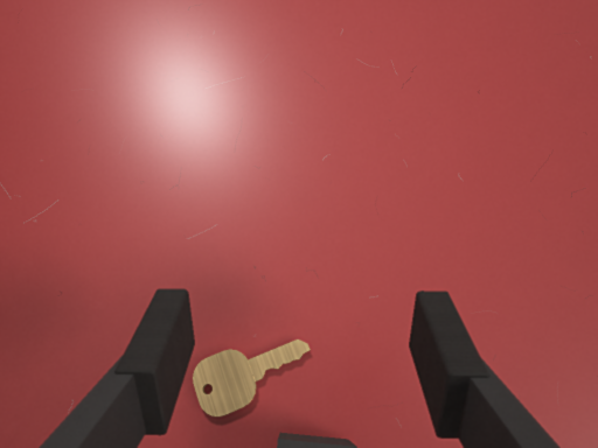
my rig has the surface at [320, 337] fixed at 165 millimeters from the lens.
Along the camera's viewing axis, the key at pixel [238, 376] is 157 millimeters out.
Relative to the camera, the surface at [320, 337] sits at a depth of 165 millimeters.
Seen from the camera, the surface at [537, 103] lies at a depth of 203 millimeters.
